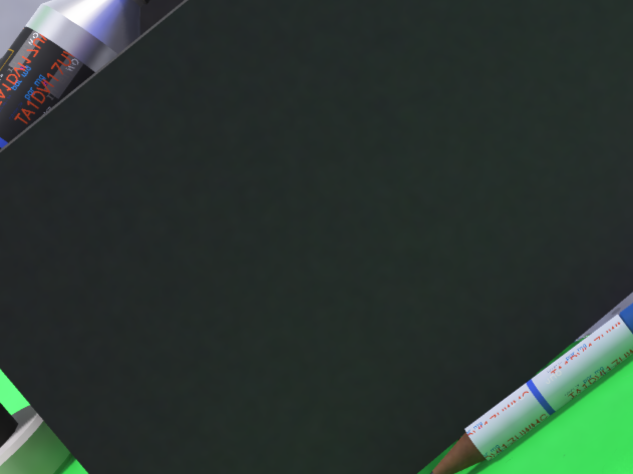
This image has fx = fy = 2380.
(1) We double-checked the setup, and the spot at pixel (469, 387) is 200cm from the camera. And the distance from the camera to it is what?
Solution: The camera is 200cm from the spot at pixel (469, 387).
